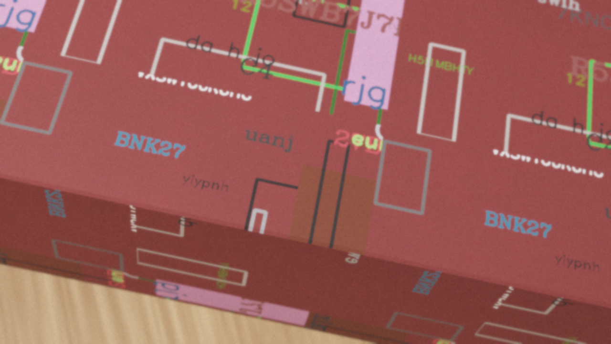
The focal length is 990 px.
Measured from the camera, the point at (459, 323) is 27 cm away.
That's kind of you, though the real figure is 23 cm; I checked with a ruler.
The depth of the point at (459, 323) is 23 cm.
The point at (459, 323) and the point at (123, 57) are 10 cm apart.
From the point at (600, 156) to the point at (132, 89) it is 11 cm.
